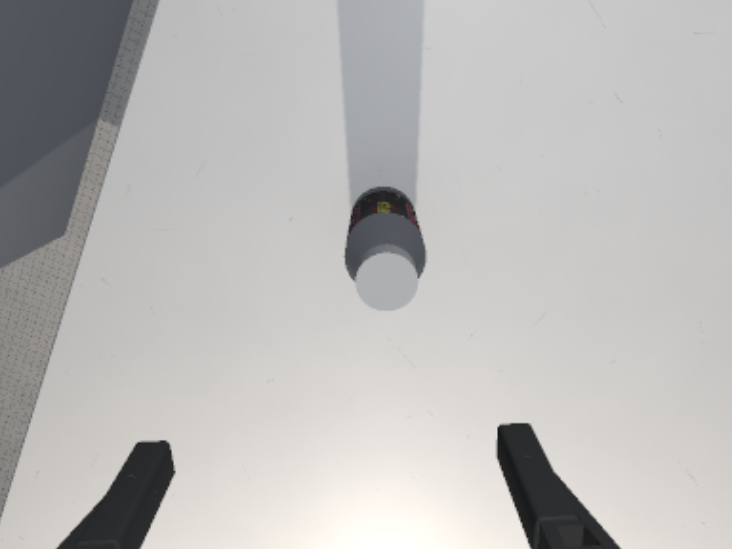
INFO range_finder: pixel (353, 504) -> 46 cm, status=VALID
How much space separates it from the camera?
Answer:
46 cm.
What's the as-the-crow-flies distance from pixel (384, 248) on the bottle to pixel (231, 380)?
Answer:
21.6 cm.
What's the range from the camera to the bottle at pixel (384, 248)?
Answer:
25.9 cm.
